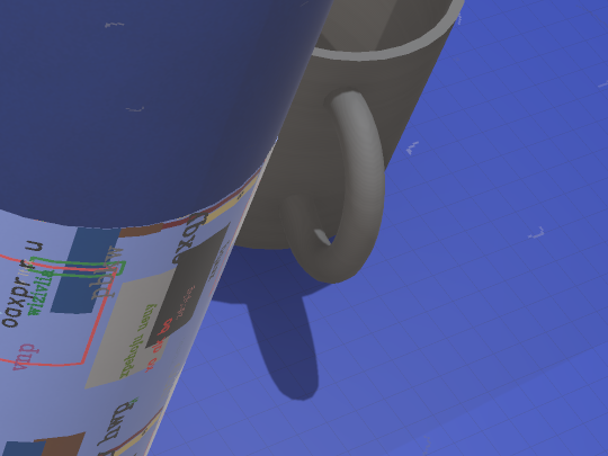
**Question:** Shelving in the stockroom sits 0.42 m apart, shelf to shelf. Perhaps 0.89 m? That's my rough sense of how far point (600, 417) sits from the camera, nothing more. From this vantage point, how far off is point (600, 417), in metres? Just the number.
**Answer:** 0.639

